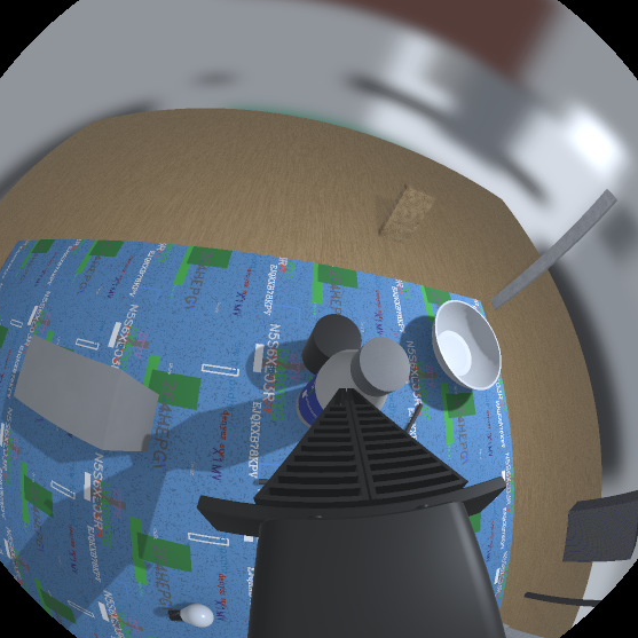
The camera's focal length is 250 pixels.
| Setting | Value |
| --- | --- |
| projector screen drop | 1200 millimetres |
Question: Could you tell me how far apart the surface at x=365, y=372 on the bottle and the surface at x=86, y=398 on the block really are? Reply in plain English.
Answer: Between the surface at x=365, y=372 on the bottle and the surface at x=86, y=398 on the block, the distance is 187 millimetres.

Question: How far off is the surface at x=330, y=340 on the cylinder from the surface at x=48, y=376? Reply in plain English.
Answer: Taking depth into account, the surface at x=330, y=340 on the cylinder and the surface at x=48, y=376 are 246 millimetres apart.

